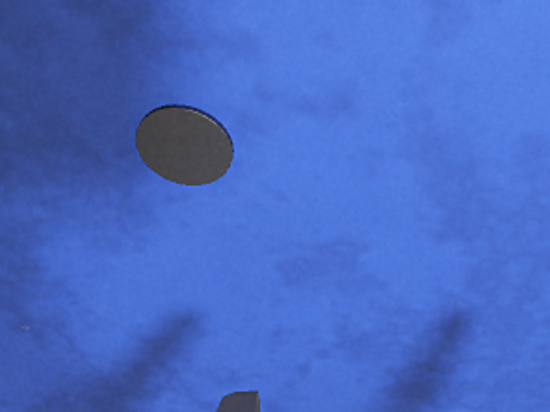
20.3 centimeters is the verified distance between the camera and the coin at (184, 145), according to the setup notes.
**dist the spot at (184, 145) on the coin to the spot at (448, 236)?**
8.4 centimeters

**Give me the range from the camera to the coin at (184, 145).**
20.3 centimeters

